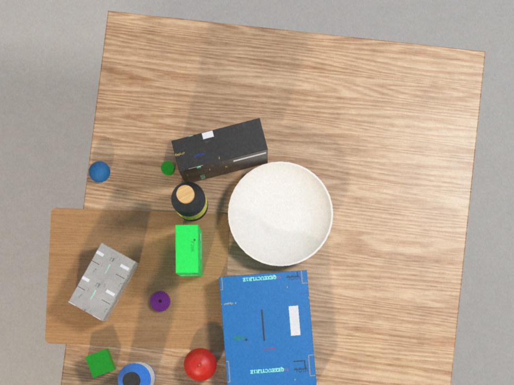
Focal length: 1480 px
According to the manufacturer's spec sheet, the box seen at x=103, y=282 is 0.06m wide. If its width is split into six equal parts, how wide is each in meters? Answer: 0.01m
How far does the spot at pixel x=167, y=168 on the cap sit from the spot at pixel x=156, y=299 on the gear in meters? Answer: 0.19m
